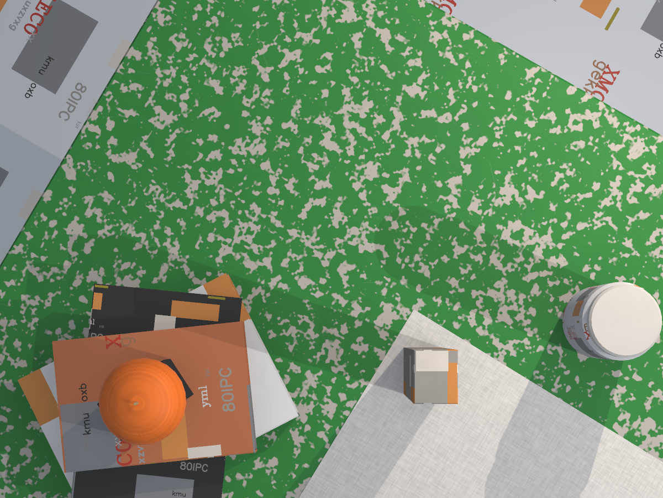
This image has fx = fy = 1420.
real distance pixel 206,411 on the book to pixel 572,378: 349 millimeters
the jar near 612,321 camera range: 1216 millimeters
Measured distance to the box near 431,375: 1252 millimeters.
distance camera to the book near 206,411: 1387 millimeters
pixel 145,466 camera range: 1411 millimeters
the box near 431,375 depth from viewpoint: 1252 millimeters
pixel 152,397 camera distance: 1261 millimeters
